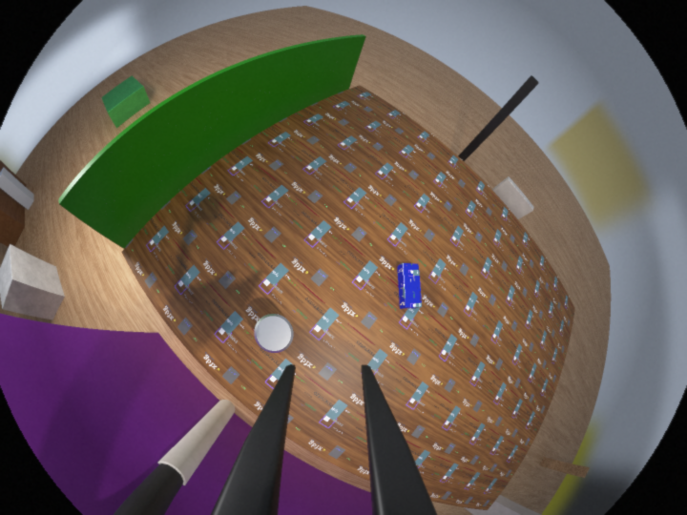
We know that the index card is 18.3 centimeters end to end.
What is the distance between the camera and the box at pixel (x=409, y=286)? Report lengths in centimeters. approx. 52.3 centimeters
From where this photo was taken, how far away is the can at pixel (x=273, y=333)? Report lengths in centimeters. approx. 34.5 centimeters
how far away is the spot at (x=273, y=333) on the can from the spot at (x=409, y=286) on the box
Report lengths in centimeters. approx. 32.9 centimeters
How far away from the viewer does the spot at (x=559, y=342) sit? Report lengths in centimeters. approx. 64.9 centimeters
